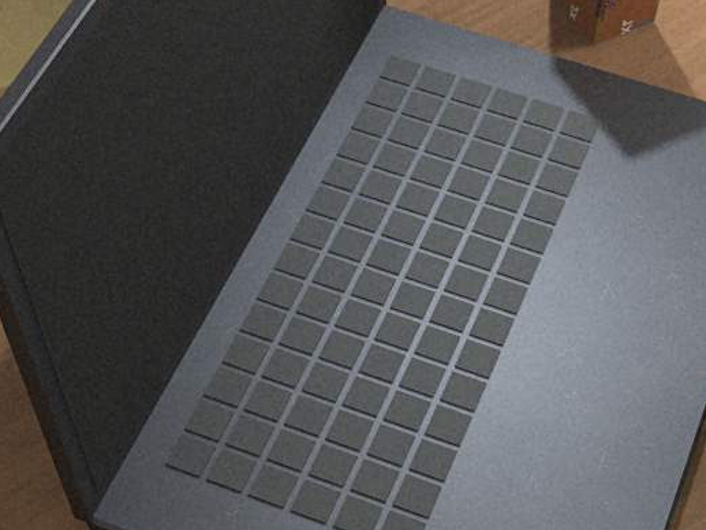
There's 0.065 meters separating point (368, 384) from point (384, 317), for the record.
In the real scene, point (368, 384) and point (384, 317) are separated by 0.065 meters, point to point.
